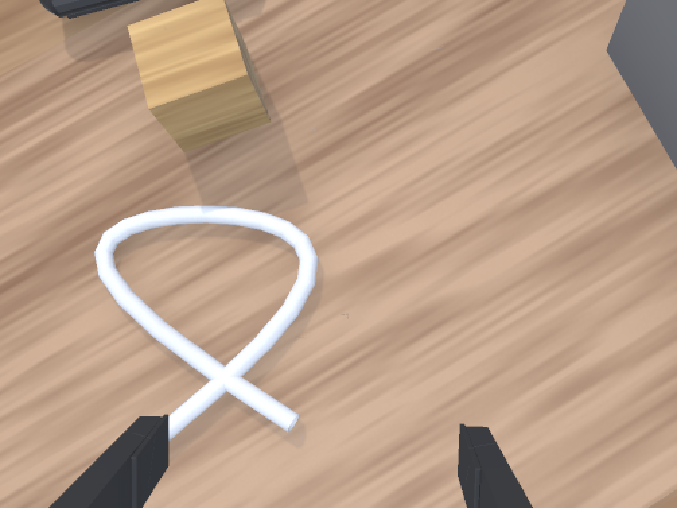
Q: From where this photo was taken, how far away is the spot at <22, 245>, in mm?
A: approx. 233 millimeters
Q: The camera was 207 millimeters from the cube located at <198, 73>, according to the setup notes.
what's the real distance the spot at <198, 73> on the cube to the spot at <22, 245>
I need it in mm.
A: approx. 83 millimeters
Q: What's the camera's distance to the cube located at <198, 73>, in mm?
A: 207 millimeters
